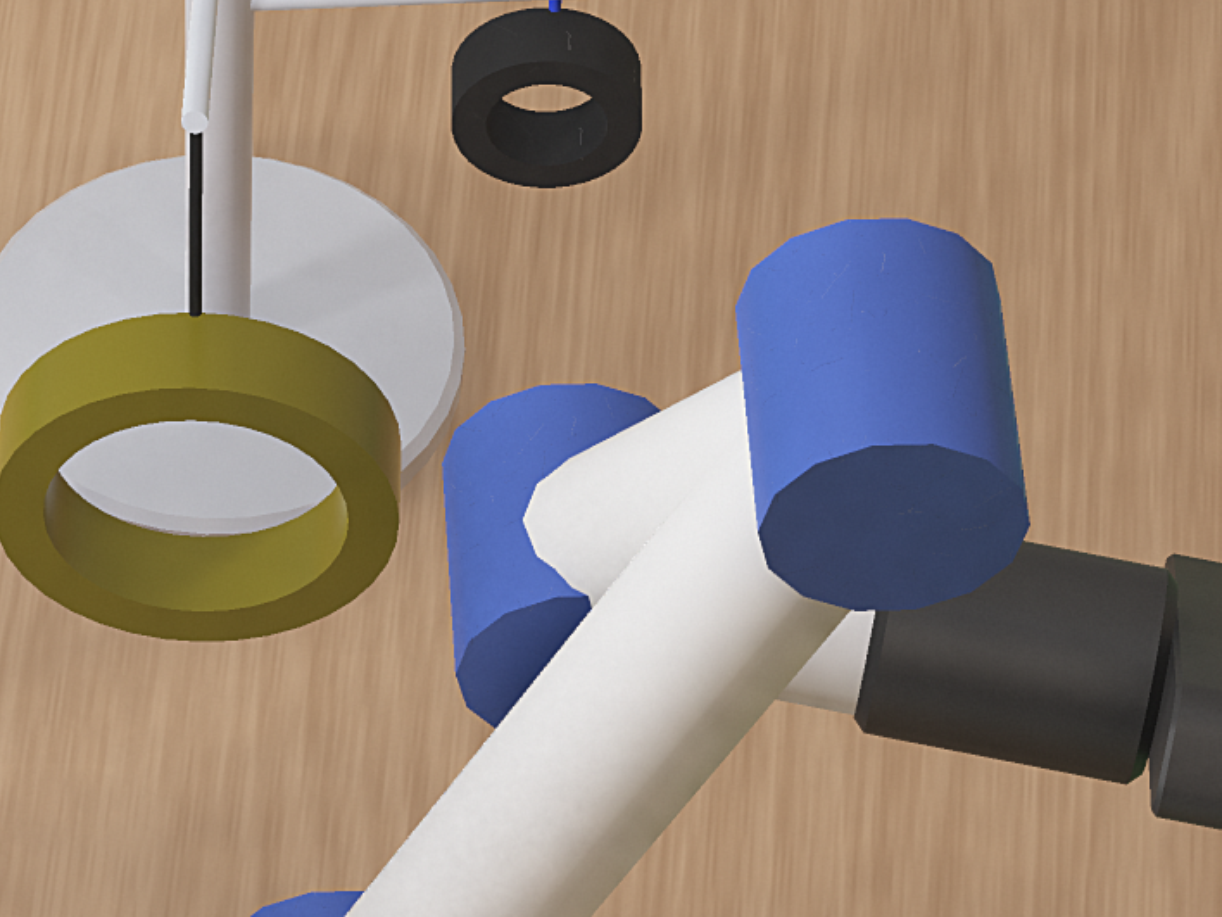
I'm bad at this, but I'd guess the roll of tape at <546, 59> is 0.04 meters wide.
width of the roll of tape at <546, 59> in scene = 0.05 meters.
